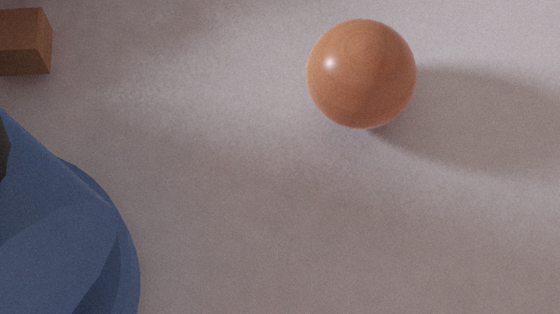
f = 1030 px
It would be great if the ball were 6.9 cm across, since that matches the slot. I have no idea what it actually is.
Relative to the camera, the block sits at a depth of 54.1 cm.
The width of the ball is 5.5 cm.
